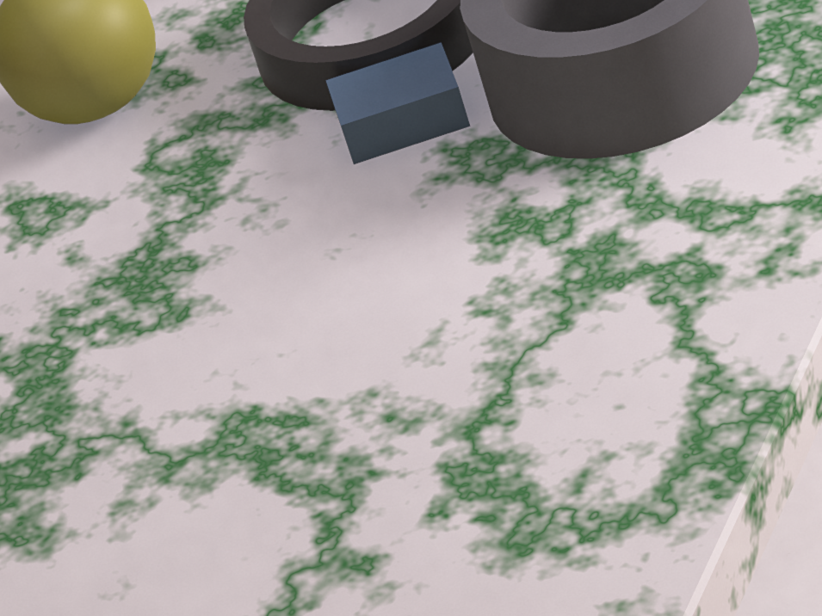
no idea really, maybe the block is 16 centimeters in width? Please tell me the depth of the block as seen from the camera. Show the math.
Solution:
Physical size ≈ 4.8 cm
Opposite edges: (340, 122), (456, 83)
Size in pixels = √((456 - 340)² + (122 - 83)²) = 122 px
Focal length ≈ 3740 px
Distance from the camera = focal length × physical size / size in pixels = 3740 × 4.8 / 122 = 147.1 cm
